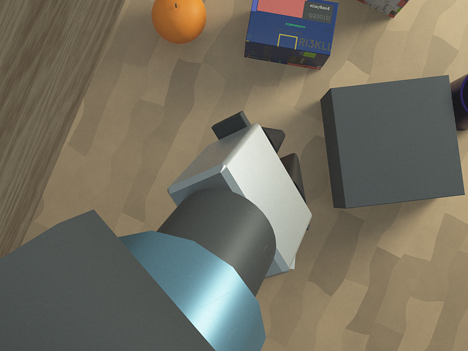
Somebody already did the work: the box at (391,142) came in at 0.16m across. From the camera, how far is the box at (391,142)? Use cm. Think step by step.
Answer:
Real size ~ 16.0 cm (your figure)
Edge pixels: (326, 149), (457, 134)
Size in pixels = sqrt((457 - 326)**2 + (149 - 134)**2) = 132 px
Focal length ~ 520 px
Depth = focal length * real size / size in pixels = 520 * 16.0 / 132 = 63.0 cm
